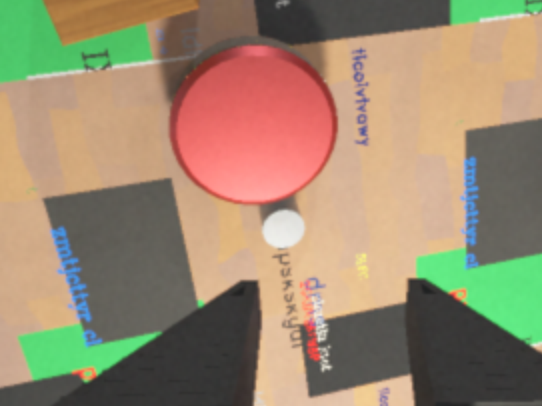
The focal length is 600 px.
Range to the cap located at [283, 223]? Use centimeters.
33.4 centimetres

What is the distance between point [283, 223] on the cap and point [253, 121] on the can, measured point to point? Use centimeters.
6.5 centimetres

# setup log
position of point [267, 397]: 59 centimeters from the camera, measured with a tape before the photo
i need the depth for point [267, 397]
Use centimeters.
59 centimetres

